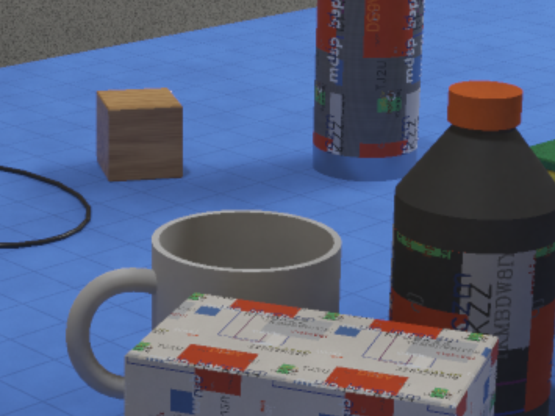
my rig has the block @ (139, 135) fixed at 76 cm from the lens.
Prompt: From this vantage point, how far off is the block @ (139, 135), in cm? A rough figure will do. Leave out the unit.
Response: 76

